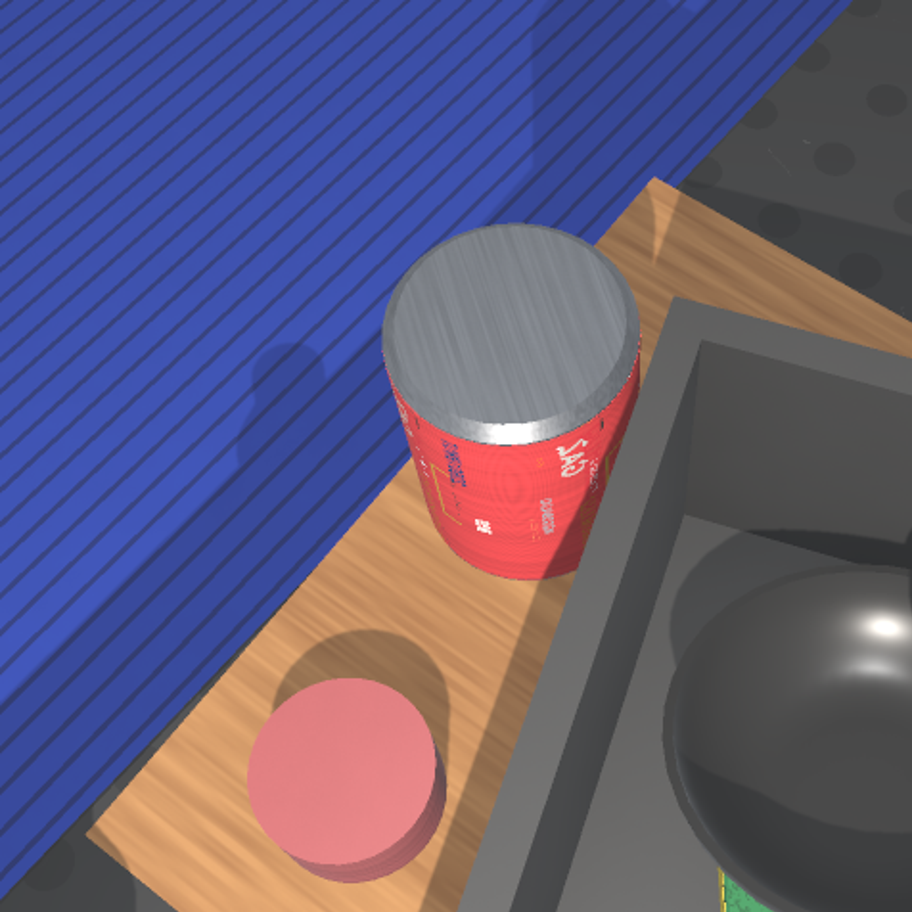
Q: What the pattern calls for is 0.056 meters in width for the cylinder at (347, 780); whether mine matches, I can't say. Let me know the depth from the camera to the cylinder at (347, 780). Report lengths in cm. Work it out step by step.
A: Physical span ≈ 6.2 cm
Edges: (278, 708), (420, 850)
Span in the image = √((420 − 278)² + (850 − 708)²) = 201 px
Focal length ≈ 1410 px
Distance from the camera = focal length × physical span / span in the image = 1410 × 6.2 / 201 = 43.5 cm
